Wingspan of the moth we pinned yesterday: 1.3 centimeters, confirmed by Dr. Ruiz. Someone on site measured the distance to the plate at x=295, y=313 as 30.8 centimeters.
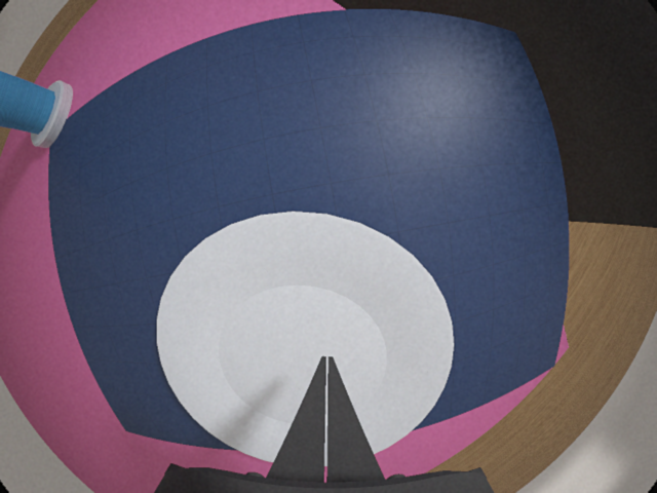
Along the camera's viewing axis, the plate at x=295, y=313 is 30.8 centimeters out.
